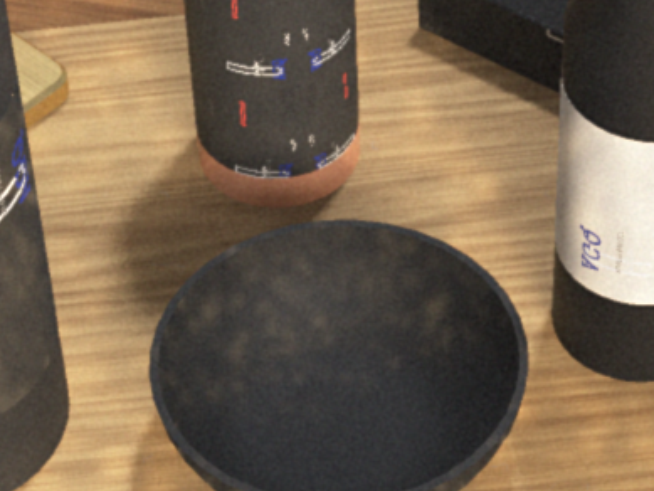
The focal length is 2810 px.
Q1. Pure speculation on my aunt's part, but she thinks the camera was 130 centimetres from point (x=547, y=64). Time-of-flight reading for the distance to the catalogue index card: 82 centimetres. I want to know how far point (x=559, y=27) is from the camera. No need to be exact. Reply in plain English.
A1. The depth is 103 centimetres.

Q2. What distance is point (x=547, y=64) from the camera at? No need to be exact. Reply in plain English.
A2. It's roughly 104 centimetres from the lens.

